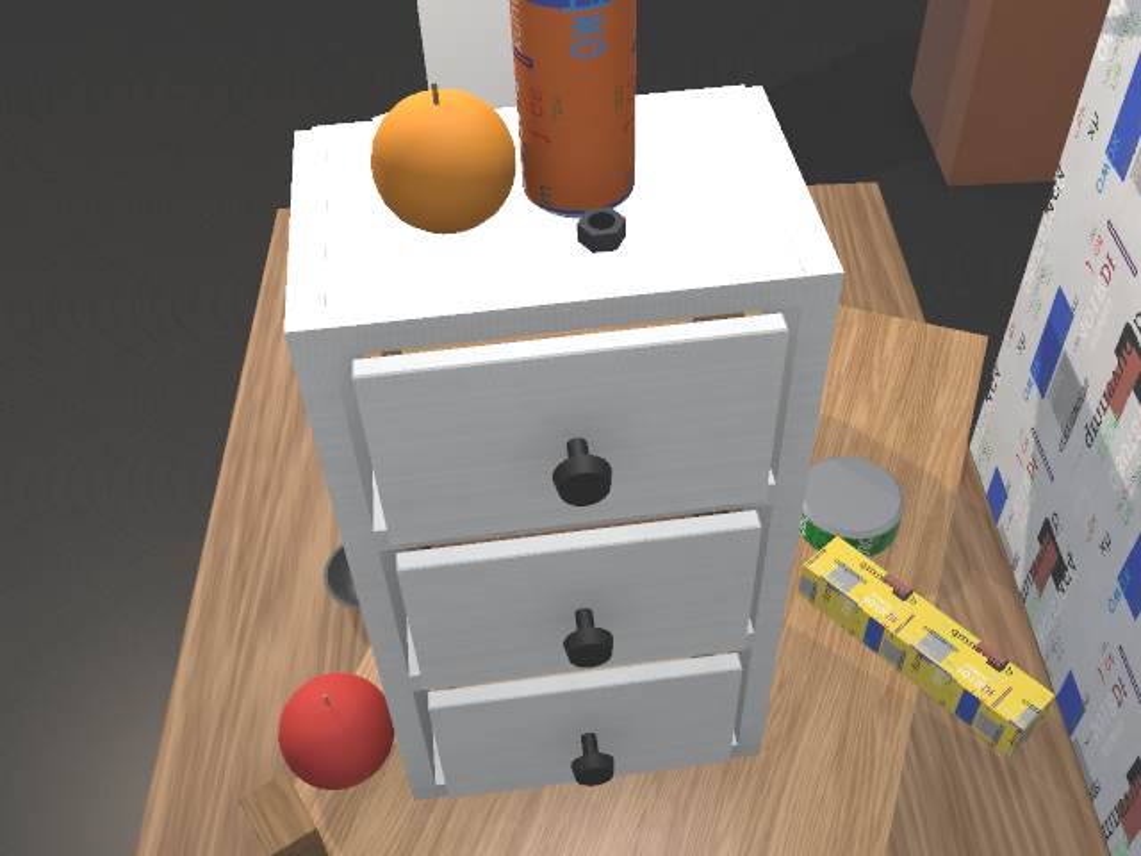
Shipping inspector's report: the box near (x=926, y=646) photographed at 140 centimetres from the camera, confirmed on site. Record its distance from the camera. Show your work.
Distance from the camera = 140.0 cm (from the question)
No estimate is needed, so the answer is 140.0 cm.
